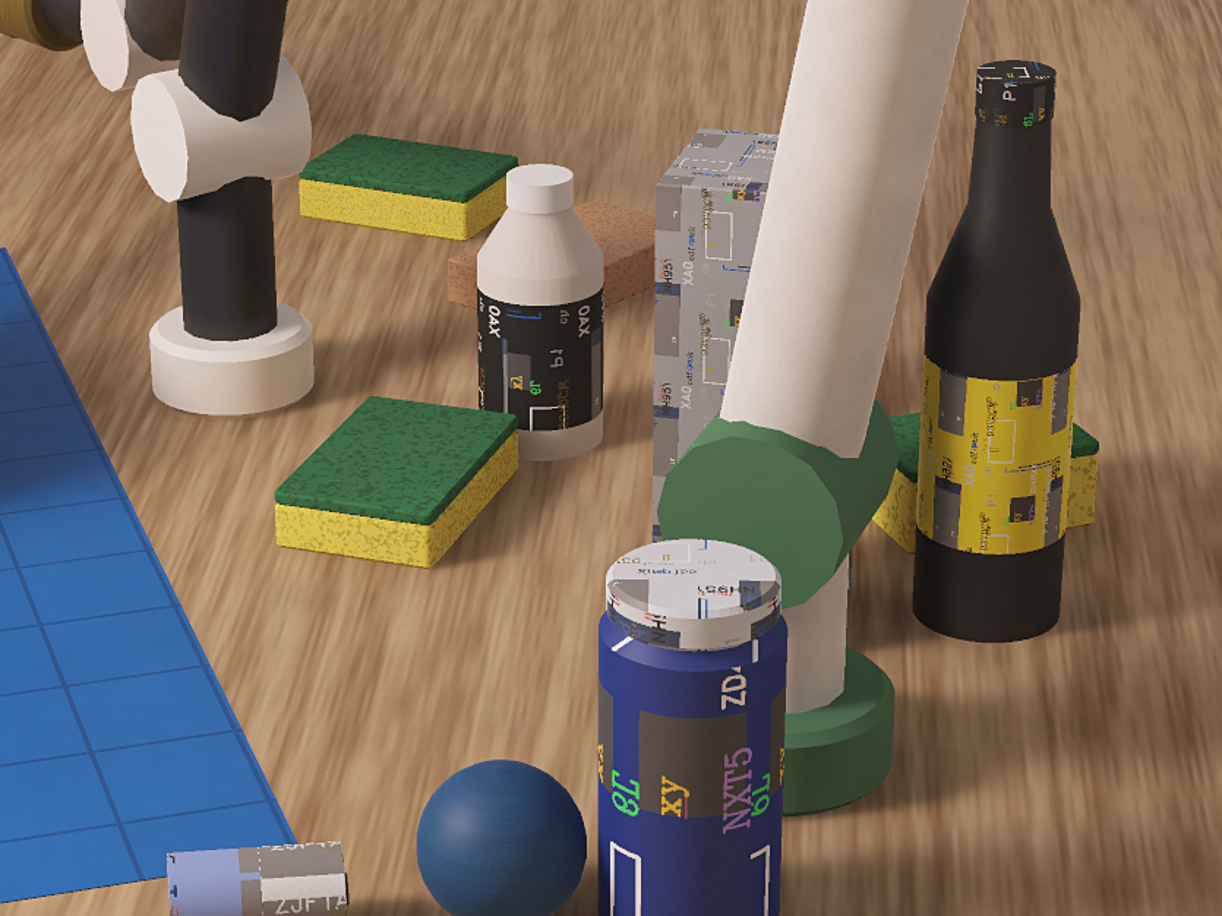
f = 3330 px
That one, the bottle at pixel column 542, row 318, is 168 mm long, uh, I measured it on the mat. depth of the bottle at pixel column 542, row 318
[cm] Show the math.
Physical size = 16.8 cm (your figure)
Edge pixels: (540, 164), (540, 460)
Size in pixels = 460 − 164 = 296 px
Depth = focal length × physical size / size in pixels = 3330 × 16.8 / 296 = 189.0 cm
